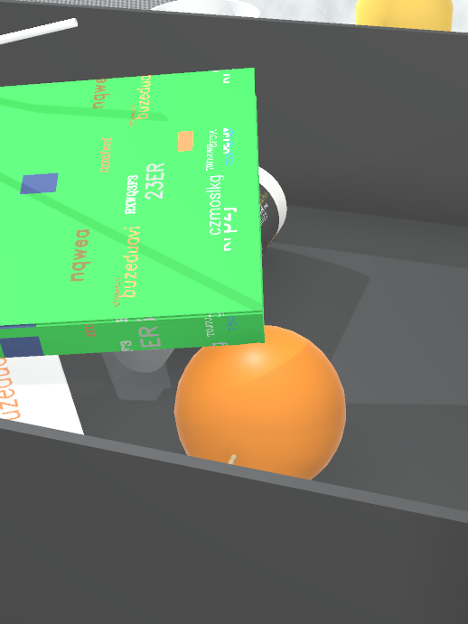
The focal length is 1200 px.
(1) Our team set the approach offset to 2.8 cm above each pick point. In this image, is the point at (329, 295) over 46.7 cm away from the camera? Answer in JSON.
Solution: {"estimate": true}
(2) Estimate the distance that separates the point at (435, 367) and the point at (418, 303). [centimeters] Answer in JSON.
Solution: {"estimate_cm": 6.1}
